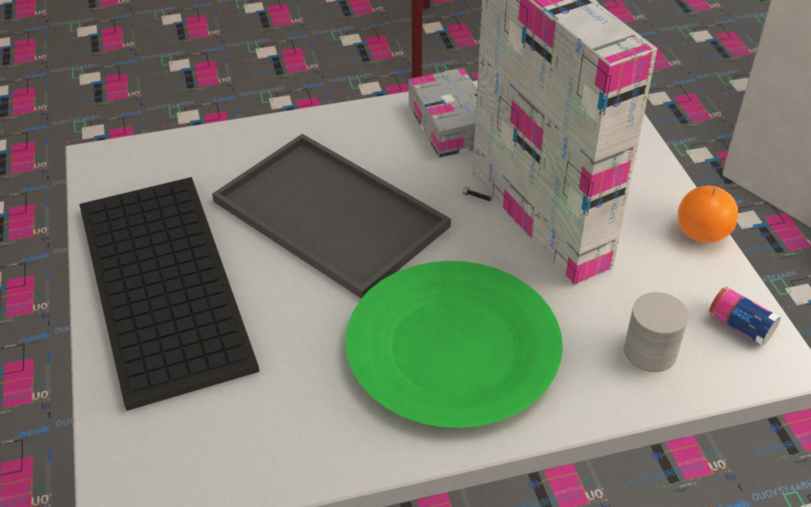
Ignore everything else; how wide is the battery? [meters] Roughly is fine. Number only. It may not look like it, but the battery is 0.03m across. 0.03
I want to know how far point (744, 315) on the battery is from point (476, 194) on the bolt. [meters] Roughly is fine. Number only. 0.31
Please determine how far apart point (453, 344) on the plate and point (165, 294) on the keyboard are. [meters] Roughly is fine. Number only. 0.28
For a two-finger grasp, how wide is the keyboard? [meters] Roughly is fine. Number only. 0.12
